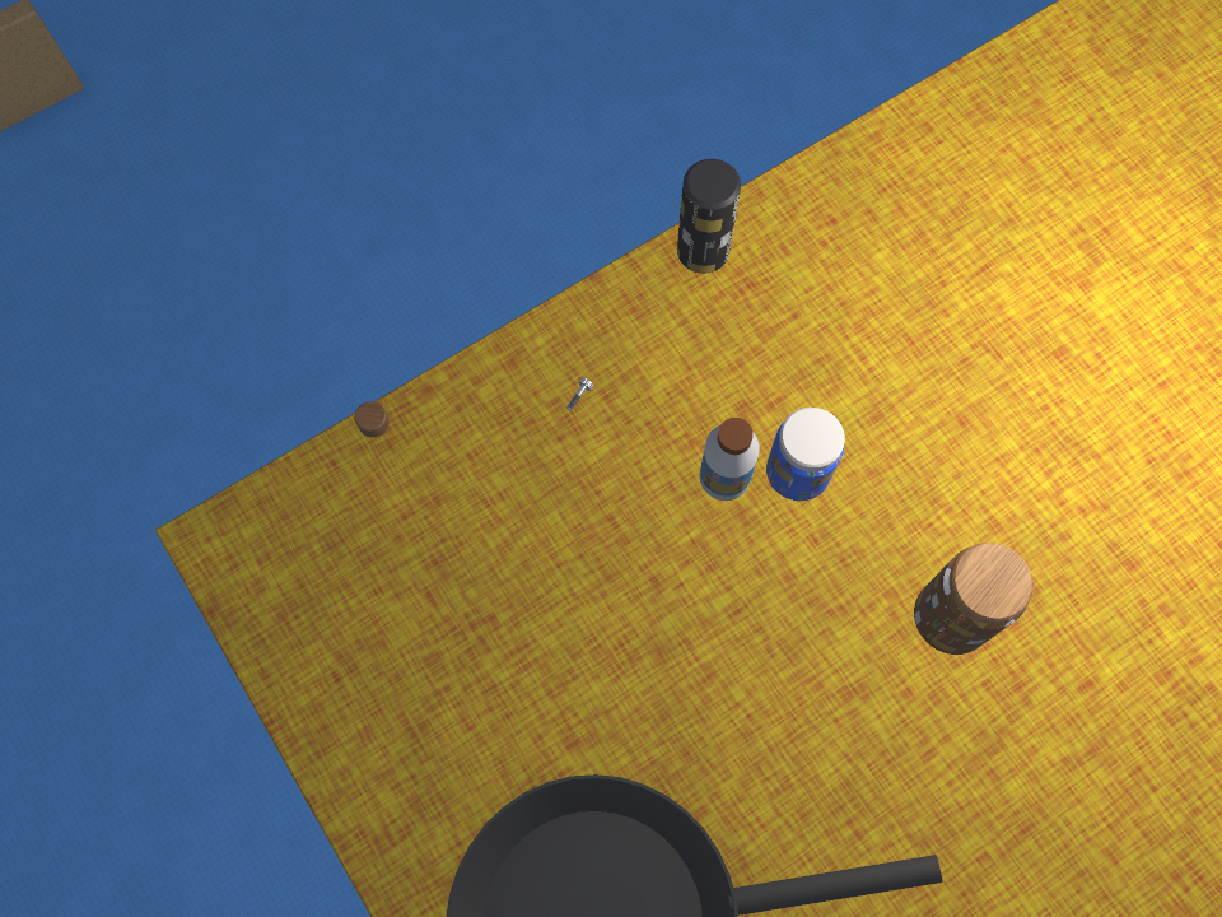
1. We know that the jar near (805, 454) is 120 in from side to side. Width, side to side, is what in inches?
I think there's been a mix-up: it looks like 2.3 in, not 120 in.
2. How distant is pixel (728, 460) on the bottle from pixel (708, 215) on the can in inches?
About 9.1 in.
